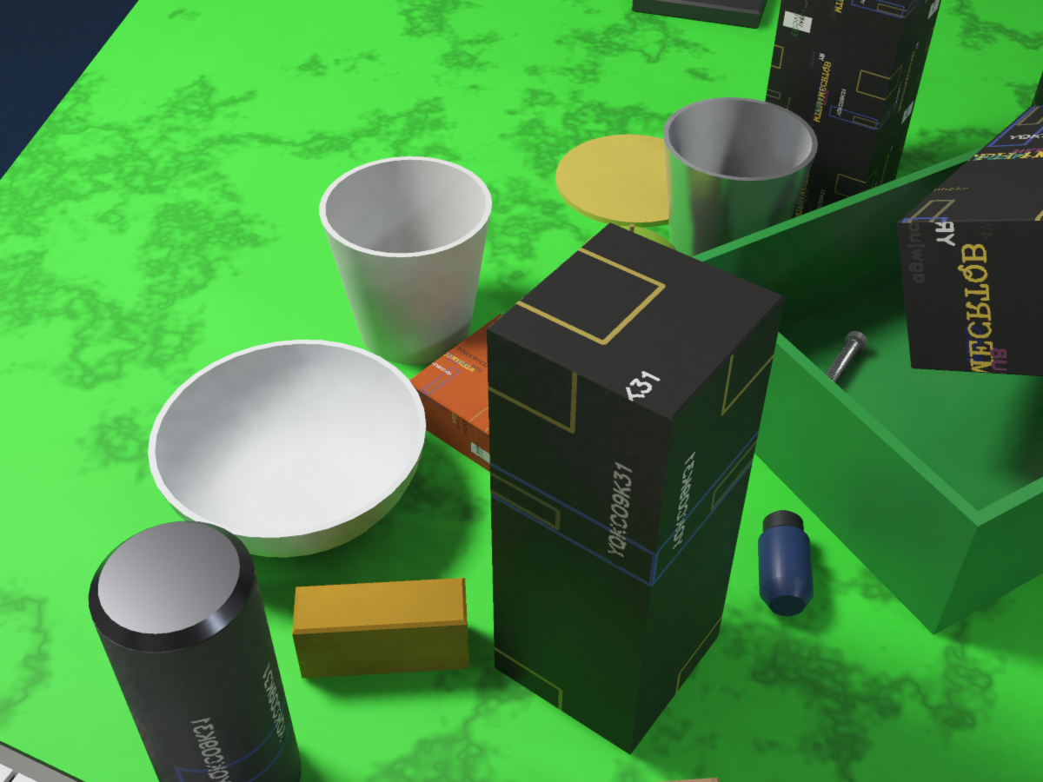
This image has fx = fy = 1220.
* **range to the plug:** 53.7 cm
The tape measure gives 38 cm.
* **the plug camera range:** 38 cm
